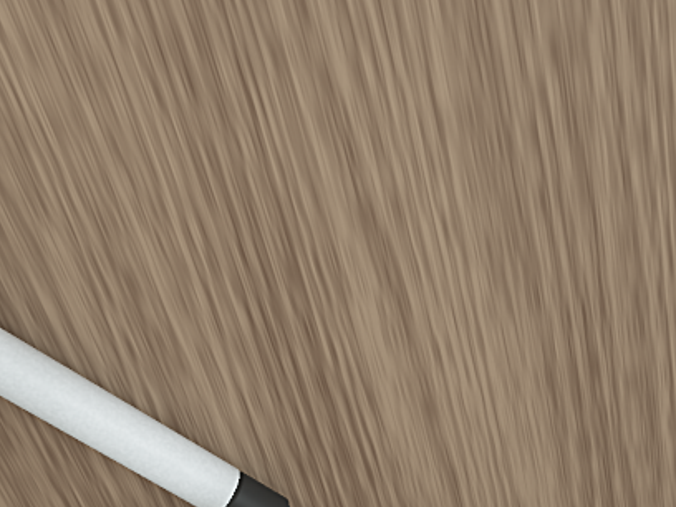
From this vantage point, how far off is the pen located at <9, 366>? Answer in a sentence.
That's 4.6 inches.

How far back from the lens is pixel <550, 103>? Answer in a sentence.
It's 4.7 inches away.

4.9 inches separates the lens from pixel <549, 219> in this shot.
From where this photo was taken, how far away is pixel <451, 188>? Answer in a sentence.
The depth is 4.8 inches.

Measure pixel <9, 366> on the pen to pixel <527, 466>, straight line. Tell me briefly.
4 inches

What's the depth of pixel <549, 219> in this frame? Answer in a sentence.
The camera is 4.9 inches from pixel <549, 219>.

